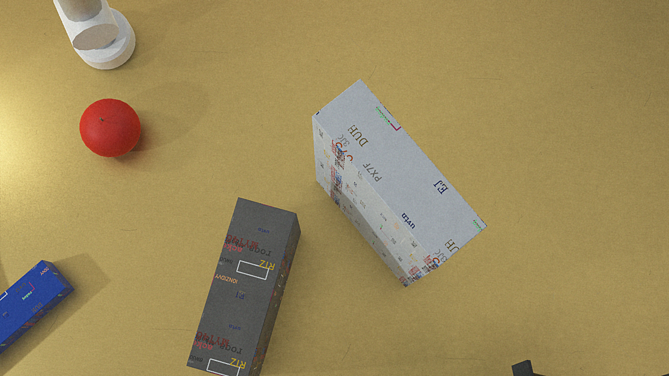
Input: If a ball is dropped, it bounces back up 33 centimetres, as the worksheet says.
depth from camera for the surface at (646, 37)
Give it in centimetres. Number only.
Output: 106
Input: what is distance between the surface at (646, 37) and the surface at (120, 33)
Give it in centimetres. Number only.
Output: 71.6
